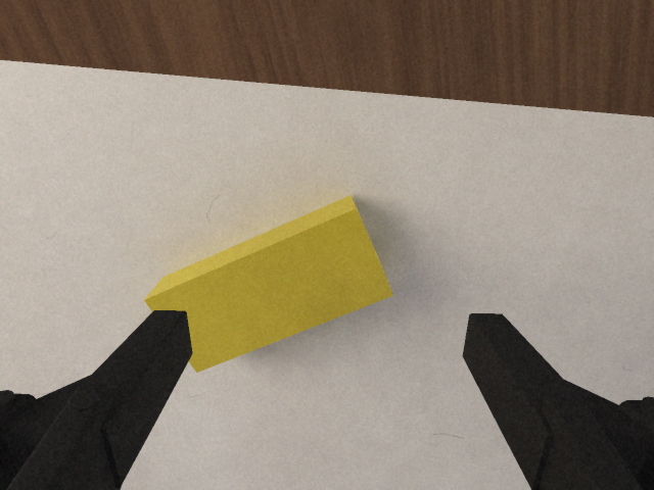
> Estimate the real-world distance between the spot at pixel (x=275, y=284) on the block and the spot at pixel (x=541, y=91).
Approximately 12.1cm.
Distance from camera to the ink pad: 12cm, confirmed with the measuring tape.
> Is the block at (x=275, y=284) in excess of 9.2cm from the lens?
yes
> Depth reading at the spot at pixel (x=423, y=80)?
Roughly 13.7cm.
